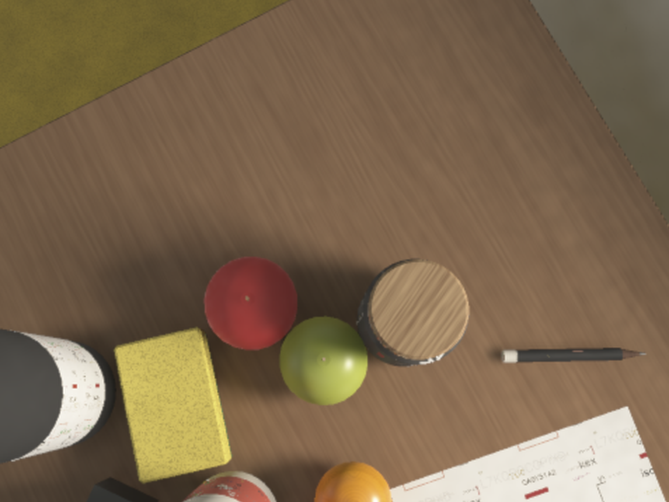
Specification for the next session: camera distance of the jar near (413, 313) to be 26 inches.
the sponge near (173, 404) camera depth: 27.1 inches.
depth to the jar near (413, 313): 24.3 inches.
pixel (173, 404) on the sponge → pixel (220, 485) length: 3.9 inches.
